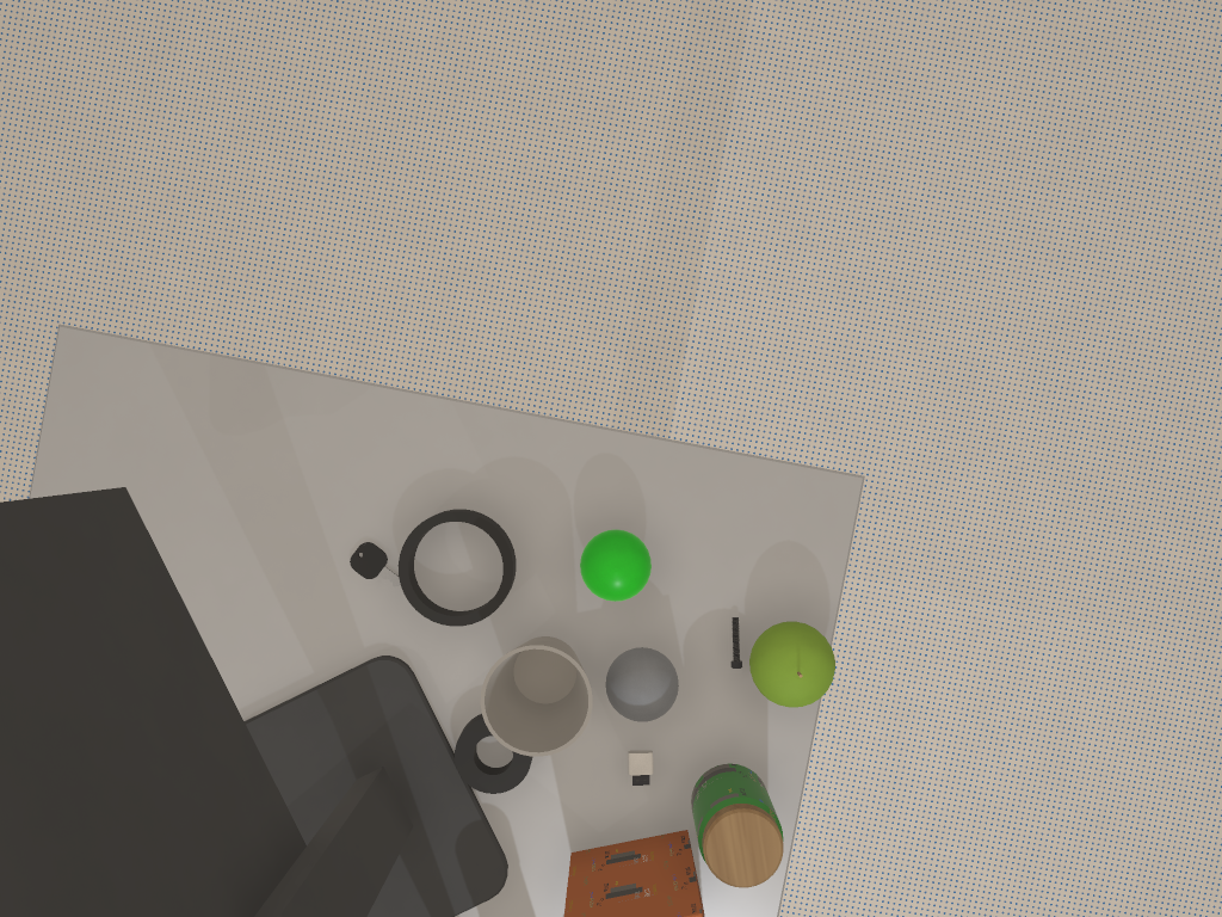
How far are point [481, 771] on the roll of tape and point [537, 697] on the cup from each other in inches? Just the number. 2.9
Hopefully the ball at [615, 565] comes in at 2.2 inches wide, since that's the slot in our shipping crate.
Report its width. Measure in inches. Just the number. 2.1
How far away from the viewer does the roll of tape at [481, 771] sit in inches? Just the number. 34.6
